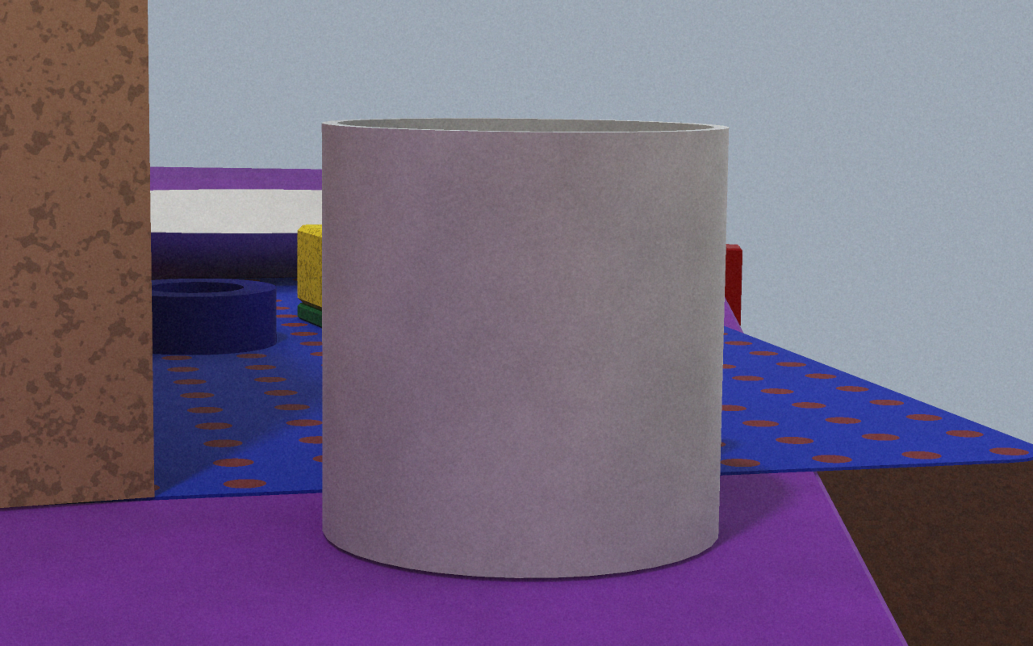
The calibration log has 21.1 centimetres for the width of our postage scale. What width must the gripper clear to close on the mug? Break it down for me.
Distance ~ 38.9 cm
Endpoints: (322, 348), (722, 348)
Apparent size = 722 - 322 = 400 px
Focal length ~ 1960 px
True size = distance * apparent size / focal length = 38.9 * 400 / 1960 = 7.9 cm
